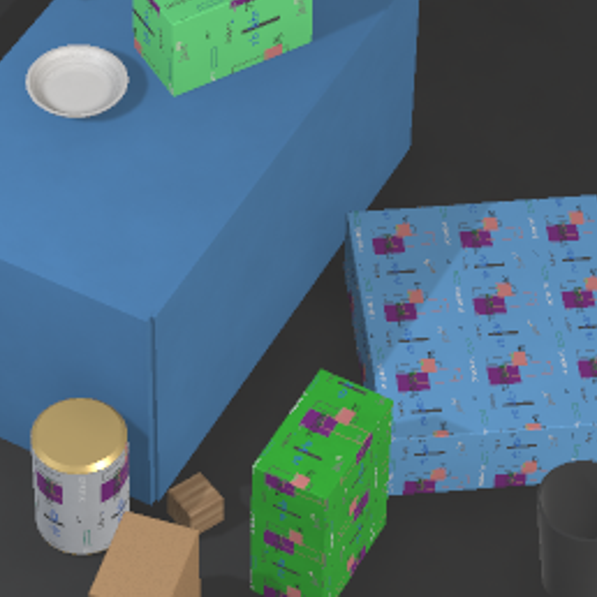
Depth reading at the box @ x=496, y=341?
The depth is 2.46 metres.

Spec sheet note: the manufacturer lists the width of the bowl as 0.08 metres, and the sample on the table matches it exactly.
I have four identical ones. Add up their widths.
That would be 0.32 metres.

